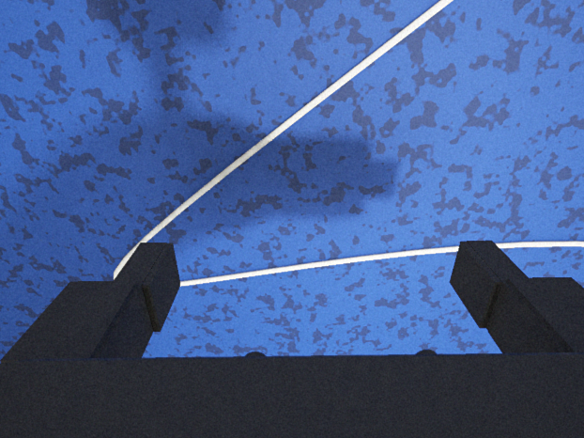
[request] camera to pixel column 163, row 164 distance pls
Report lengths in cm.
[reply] 20.4 centimetres.
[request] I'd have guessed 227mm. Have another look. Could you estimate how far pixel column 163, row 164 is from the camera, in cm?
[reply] 20.4 centimetres.
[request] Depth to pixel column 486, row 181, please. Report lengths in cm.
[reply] 20.1 centimetres.
